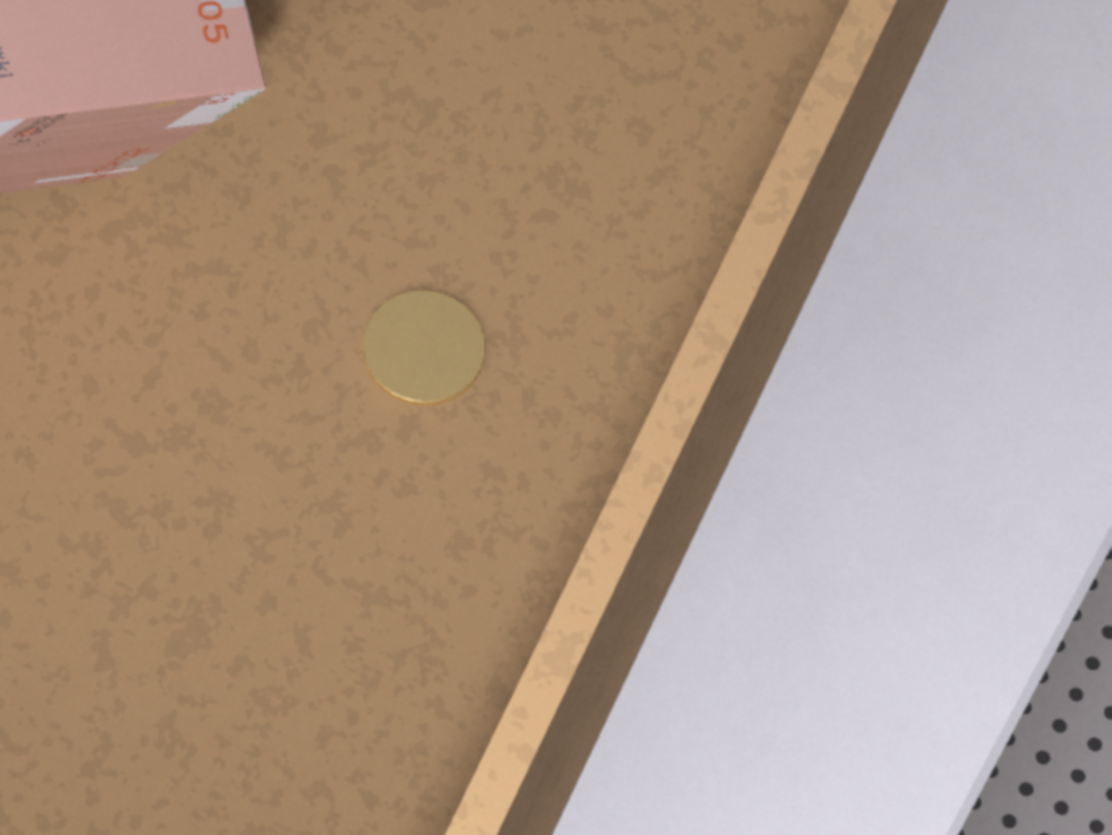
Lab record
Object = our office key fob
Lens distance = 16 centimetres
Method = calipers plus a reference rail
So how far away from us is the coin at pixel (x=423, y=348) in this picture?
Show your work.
Physical size ≈ 2.4 cm
Edge pixels: (362, 348), (485, 348)
Apparent size = 485 - 362 = 123 px
Focal length ≈ 4380 px
Depth = focal length × physical size / apparent size = 4380 × 2.4 / 123 = 85.5 cm
